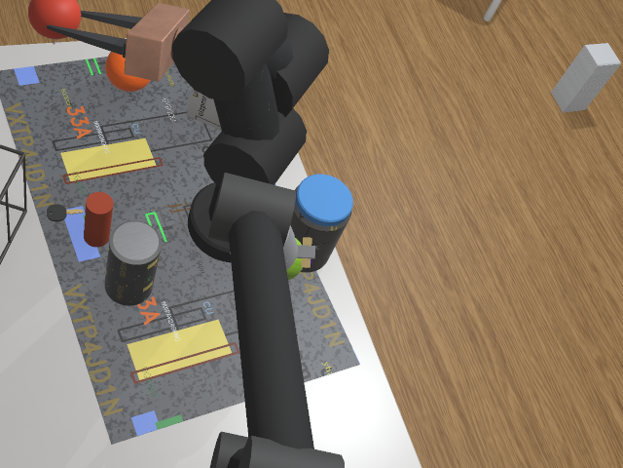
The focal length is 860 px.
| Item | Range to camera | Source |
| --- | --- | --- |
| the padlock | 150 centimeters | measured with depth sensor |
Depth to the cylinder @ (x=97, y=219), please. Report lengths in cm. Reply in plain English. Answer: Somewhere near 116.8cm.
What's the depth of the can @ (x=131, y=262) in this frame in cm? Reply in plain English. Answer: I'd say 109.3cm.
